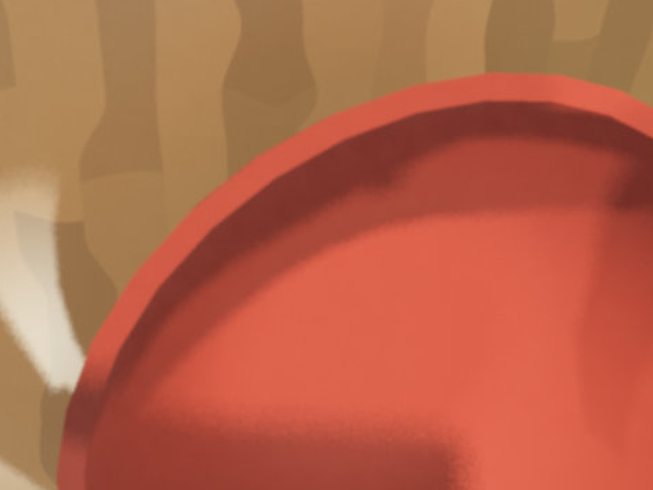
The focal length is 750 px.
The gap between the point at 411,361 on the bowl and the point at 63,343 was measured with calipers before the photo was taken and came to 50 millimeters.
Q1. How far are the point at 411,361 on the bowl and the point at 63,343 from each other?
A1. 50 millimeters

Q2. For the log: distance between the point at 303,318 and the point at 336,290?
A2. about 6 millimeters

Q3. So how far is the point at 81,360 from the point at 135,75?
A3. about 38 millimeters

